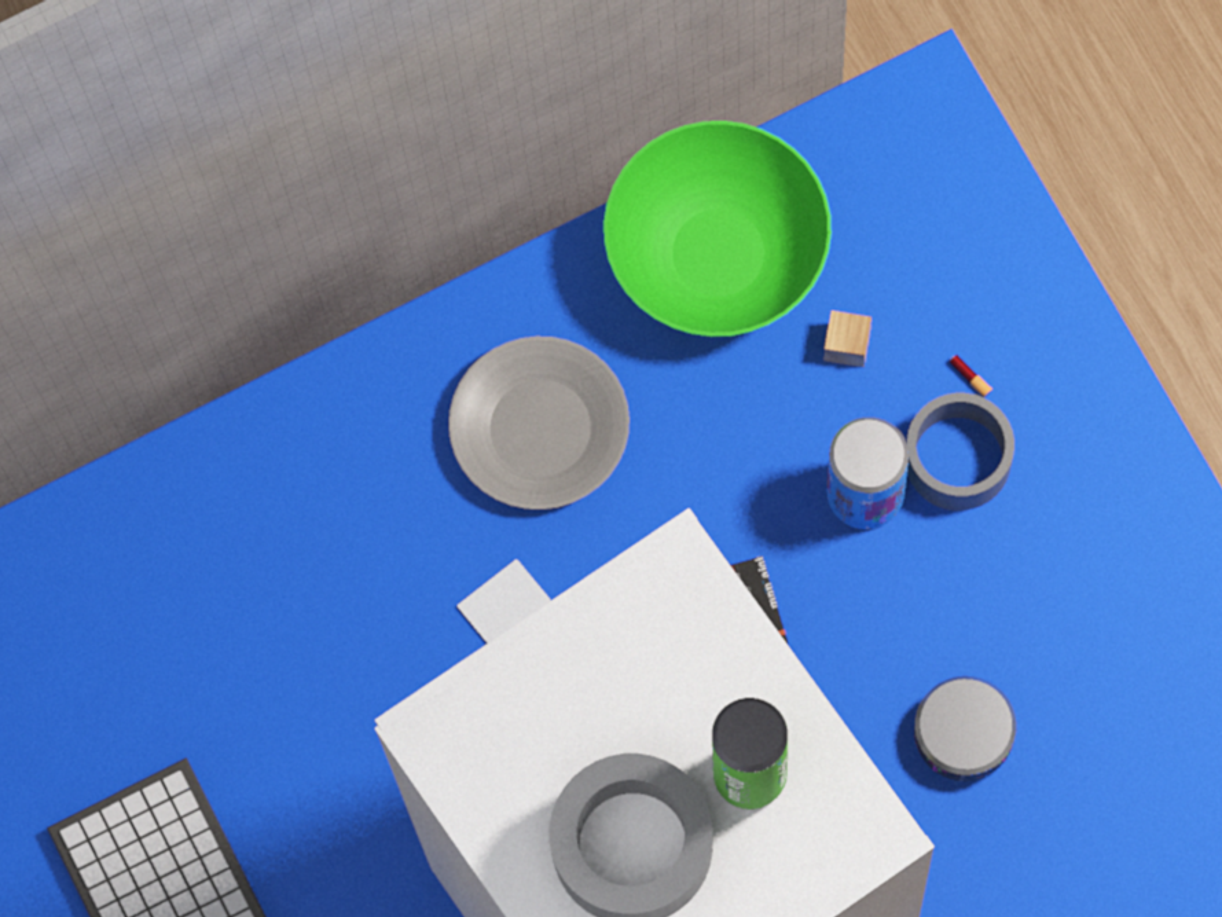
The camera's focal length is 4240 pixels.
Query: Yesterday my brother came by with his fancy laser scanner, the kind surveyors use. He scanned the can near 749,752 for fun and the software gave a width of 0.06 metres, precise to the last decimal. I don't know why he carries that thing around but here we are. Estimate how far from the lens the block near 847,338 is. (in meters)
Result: 4.31
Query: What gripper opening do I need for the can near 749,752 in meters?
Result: 0.06
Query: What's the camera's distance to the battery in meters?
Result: 4.33
